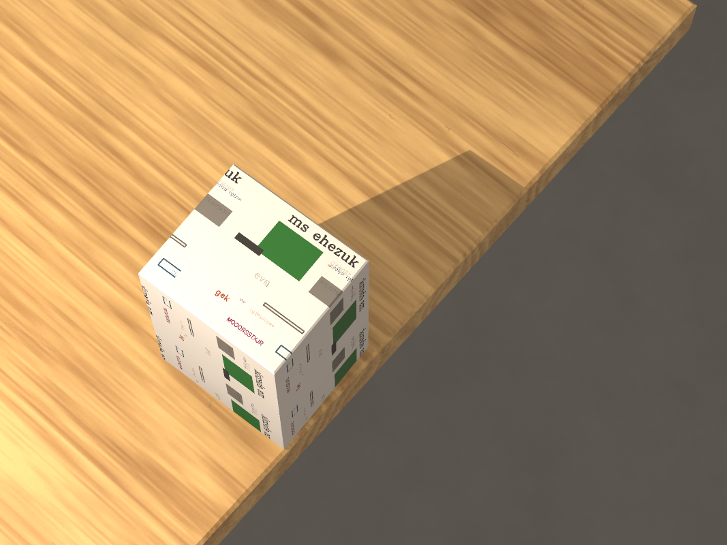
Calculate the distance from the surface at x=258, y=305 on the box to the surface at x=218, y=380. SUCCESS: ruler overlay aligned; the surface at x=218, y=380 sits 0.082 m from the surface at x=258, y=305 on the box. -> 0.082 m.
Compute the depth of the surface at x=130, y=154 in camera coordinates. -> 1.018 m.
